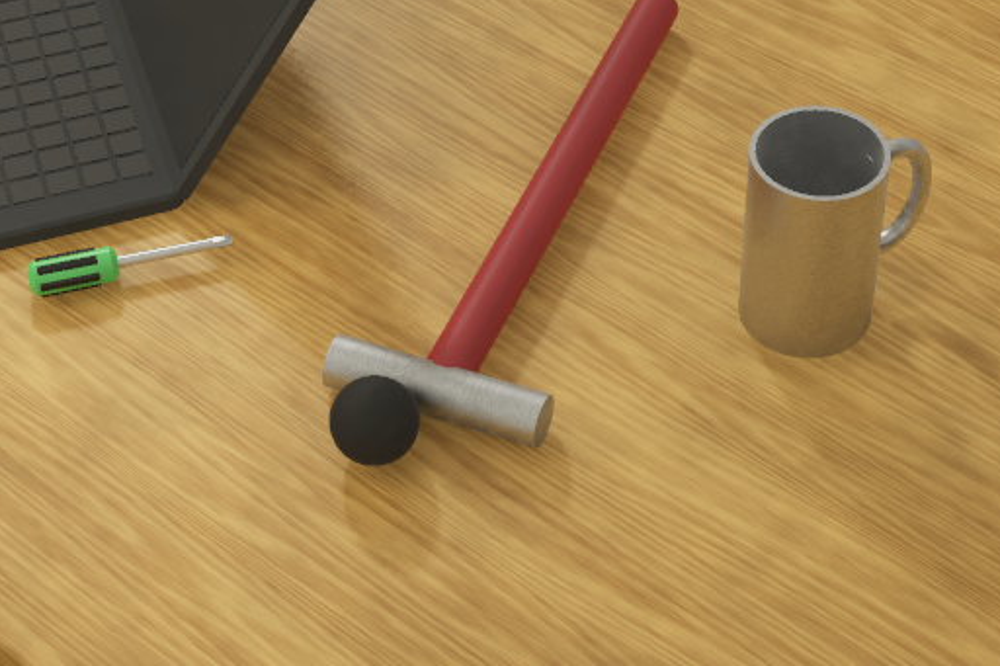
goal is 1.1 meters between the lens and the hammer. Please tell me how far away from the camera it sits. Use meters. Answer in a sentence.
It's about 1.23 meters away.
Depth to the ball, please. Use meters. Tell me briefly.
1.13 meters, roughly.
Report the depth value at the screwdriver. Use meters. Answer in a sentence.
It's 1.23 meters away.
